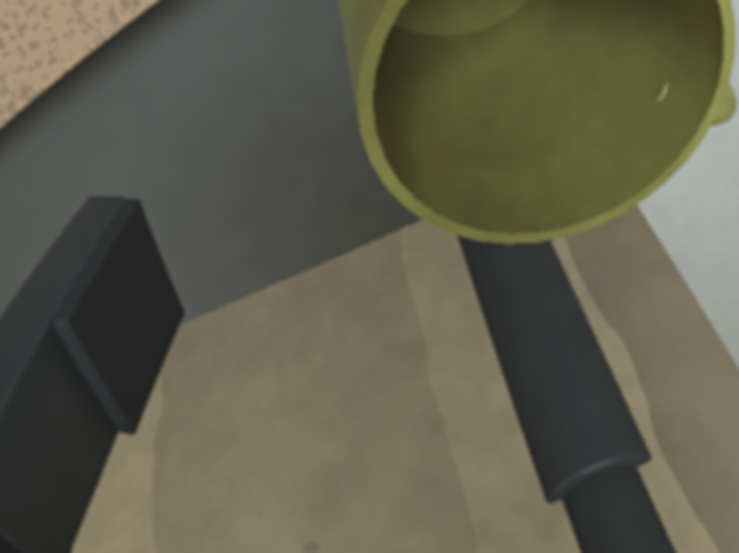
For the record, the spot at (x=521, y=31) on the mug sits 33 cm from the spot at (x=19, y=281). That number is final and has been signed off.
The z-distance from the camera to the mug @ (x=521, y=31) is 30 cm.
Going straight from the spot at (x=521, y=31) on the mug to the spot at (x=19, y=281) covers 33 cm.
